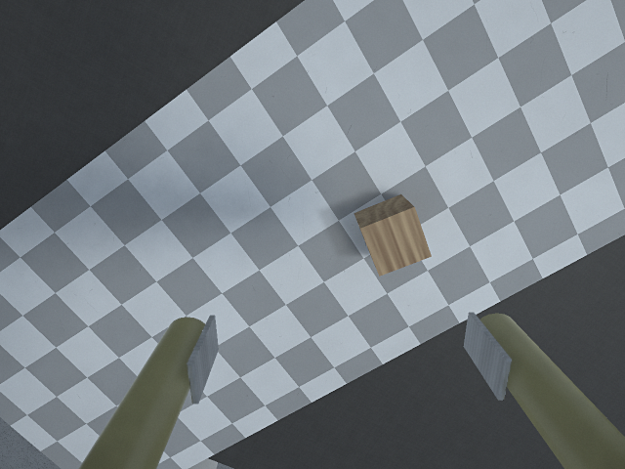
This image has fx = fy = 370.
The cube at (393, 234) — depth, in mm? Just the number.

208

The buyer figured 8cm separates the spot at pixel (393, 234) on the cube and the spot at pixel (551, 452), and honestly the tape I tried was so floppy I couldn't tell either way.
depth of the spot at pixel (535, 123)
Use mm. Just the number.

220

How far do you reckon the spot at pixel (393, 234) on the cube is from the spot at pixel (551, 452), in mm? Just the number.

250

